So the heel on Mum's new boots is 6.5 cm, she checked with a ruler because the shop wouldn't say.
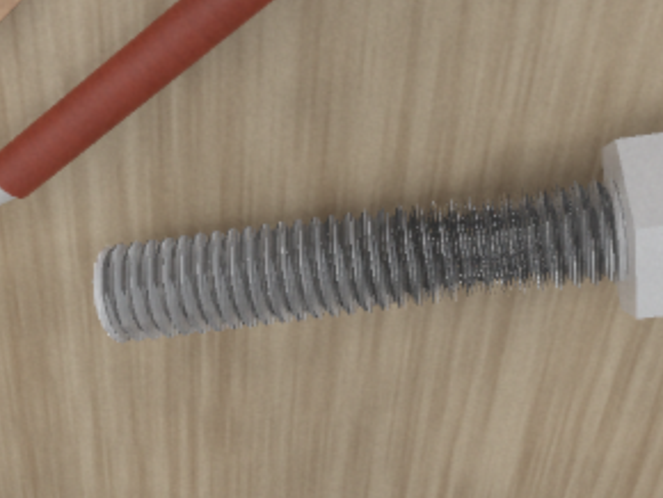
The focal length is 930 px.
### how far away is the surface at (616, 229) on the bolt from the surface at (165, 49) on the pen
About 8.4 cm.

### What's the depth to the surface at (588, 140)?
About 17.5 cm.

